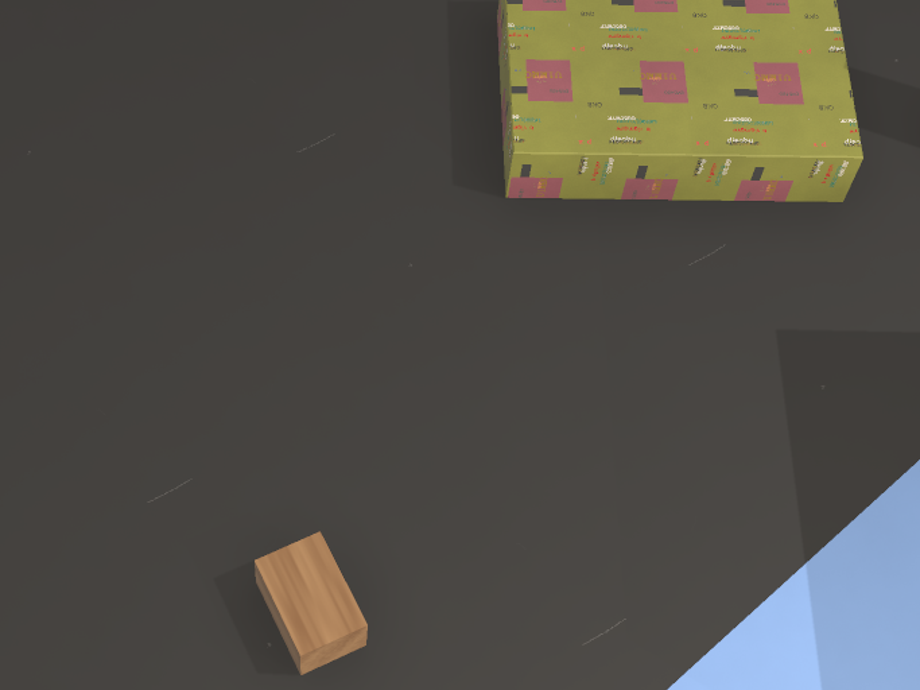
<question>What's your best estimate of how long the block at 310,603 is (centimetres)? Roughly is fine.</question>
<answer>6 centimetres.</answer>
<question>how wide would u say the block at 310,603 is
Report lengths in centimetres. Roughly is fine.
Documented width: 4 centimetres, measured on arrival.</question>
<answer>4 centimetres.</answer>
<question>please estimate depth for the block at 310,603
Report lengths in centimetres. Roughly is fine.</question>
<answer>89 centimetres.</answer>
